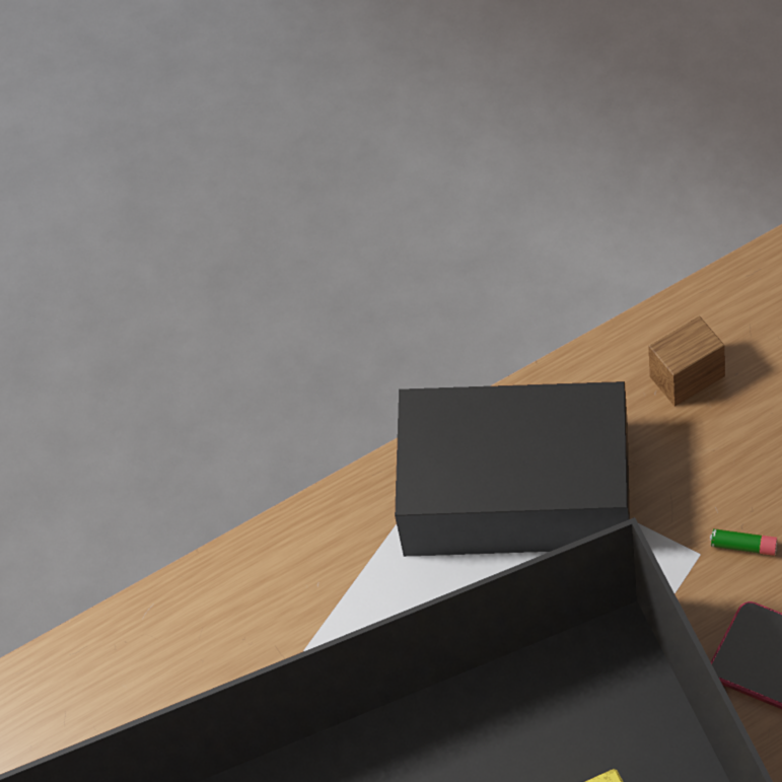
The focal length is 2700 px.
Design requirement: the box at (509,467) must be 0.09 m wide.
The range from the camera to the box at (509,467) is 2.04 m.
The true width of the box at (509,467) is 0.18 m.
